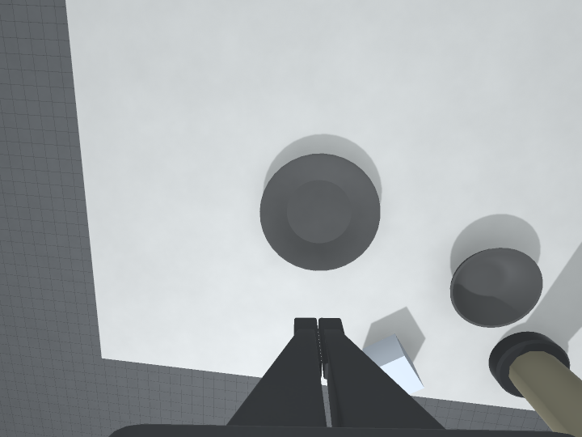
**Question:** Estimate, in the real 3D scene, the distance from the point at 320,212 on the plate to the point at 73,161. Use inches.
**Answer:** About 45.3 inches.

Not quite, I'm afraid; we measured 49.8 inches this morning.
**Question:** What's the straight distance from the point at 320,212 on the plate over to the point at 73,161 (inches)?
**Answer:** 49.8 inches.

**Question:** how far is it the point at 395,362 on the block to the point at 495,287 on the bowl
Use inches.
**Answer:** About 7 inches.

